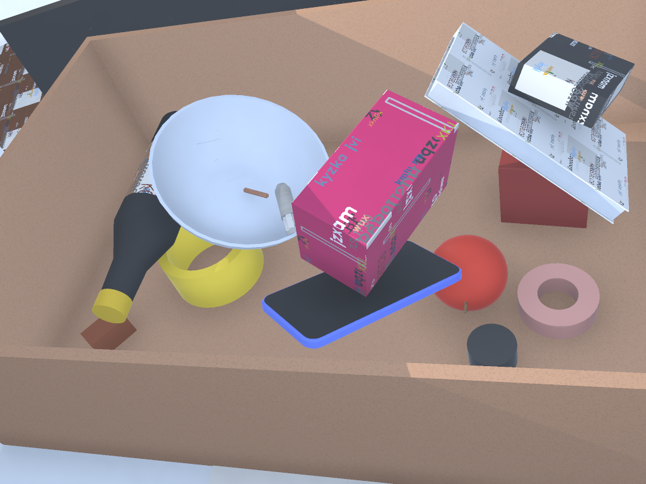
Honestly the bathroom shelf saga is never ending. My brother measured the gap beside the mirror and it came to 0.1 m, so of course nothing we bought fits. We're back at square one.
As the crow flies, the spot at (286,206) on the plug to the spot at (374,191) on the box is 0.14 m.
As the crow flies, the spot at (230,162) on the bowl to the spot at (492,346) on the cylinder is 0.3 m.
